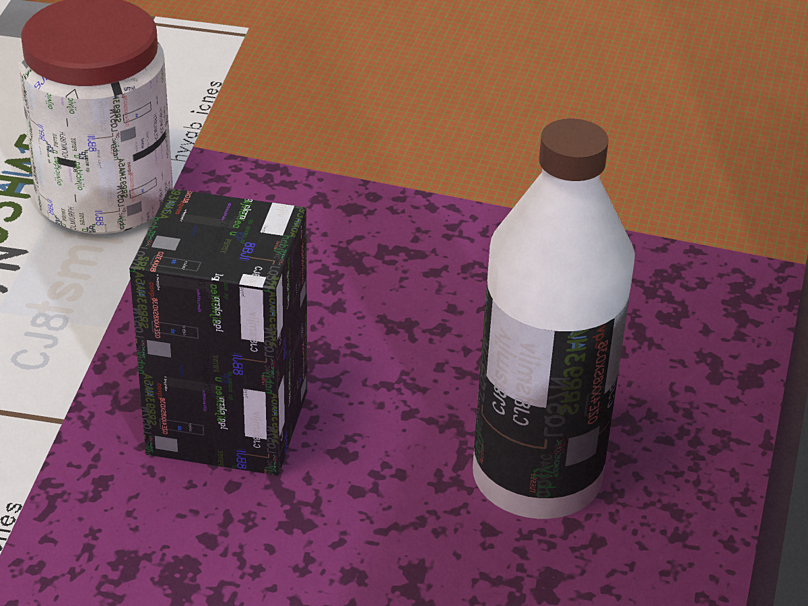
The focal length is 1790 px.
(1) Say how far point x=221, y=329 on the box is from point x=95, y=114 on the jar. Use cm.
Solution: 20.7 cm
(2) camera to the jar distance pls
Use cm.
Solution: 101.1 cm
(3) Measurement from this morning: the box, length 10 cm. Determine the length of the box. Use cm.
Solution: 10 cm
